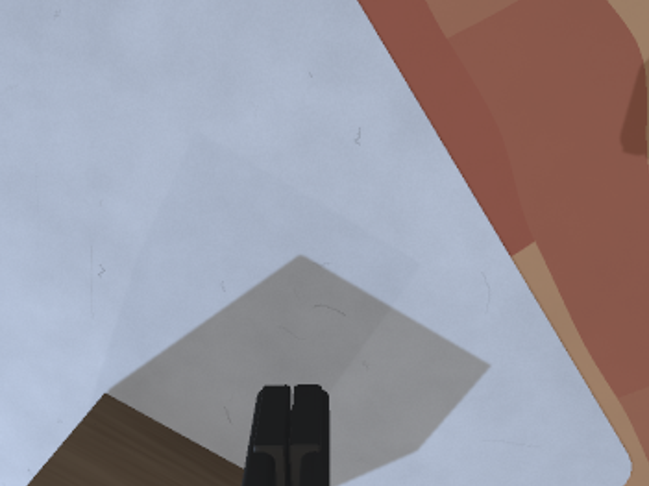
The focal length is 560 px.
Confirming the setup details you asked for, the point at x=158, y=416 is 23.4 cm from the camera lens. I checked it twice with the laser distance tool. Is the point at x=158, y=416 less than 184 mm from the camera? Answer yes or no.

No.

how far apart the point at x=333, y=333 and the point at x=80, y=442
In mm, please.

103 mm.

